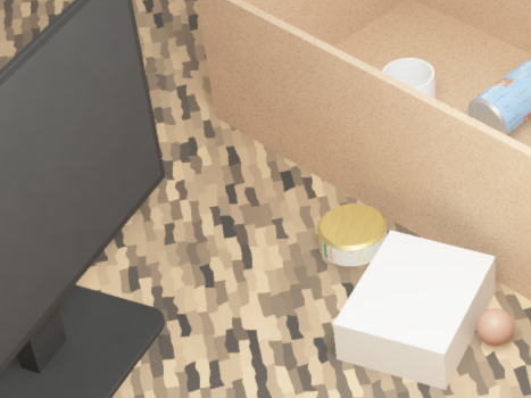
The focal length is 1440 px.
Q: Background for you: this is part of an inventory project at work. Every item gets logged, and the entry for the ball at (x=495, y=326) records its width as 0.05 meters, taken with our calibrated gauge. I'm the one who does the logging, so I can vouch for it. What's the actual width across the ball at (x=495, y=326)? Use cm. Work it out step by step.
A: Physical span ≈ 5.0 cm (from the question)
So the width is 5.0 cm.
